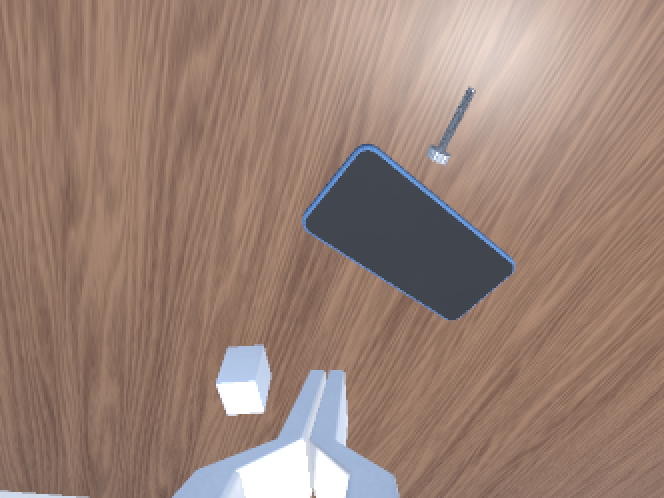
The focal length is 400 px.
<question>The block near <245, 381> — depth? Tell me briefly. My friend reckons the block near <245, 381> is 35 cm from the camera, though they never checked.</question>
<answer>31.4 cm or so.</answer>
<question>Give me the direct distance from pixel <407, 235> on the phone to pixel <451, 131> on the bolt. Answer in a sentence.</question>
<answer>I get 7.5 cm.</answer>
